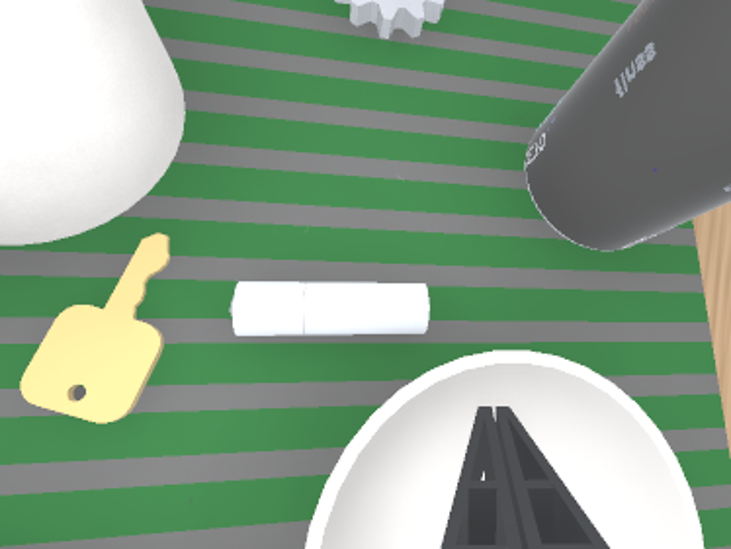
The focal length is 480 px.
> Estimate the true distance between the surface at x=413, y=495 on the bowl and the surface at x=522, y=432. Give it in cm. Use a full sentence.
Between the surface at x=413, y=495 on the bowl and the surface at x=522, y=432, the distance is 5.4 centimeters.
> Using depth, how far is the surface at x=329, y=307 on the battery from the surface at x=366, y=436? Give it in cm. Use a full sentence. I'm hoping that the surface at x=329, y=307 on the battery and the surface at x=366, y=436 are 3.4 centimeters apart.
The segment joining the surface at x=329, y=307 on the battery and the surface at x=366, y=436 has a length of 3.5 centimeters.
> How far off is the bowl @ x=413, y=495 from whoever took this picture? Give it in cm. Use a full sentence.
In camera coordinates, the bowl @ x=413, y=495 has a depth of 13.1 centimeters.
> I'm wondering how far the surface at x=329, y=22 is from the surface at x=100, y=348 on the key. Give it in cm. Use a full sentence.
A straight line from the surface at x=100, y=348 on the key to the surface at x=329, y=22 would be 11.9 centimeters long.
